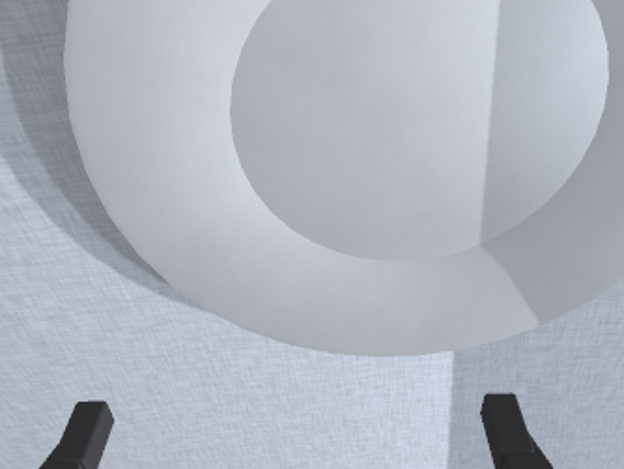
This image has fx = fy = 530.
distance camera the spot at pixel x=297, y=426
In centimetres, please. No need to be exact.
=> 34 centimetres.
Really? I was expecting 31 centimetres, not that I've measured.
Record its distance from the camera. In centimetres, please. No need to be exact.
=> Its depth is about 34 centimetres.
